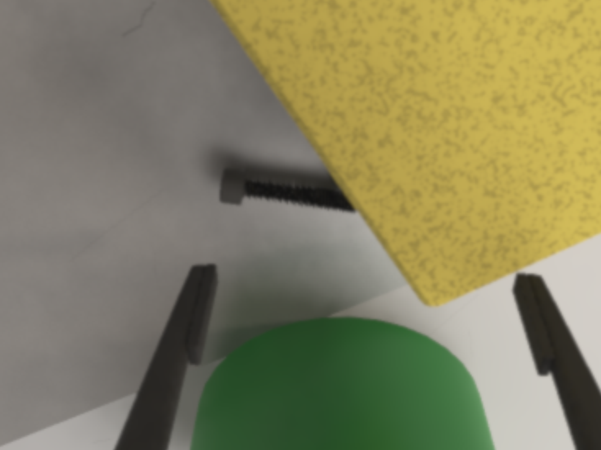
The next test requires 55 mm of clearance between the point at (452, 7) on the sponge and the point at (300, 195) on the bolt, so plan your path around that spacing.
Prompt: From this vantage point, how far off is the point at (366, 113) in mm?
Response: 125 mm

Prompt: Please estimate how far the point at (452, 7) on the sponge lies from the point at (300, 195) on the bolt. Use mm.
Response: 70 mm

